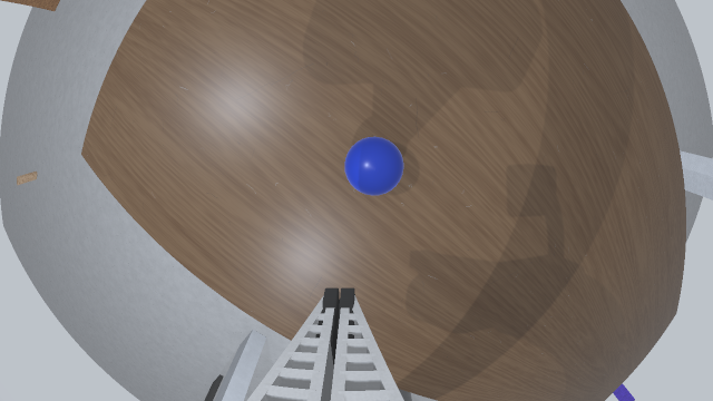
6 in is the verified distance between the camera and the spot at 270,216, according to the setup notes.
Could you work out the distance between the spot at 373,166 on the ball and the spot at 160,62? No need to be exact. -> 7 in.
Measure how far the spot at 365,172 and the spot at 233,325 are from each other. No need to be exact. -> 48 in.
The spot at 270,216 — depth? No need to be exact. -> 6 in.
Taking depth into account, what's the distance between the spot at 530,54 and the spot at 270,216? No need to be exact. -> 8 in.
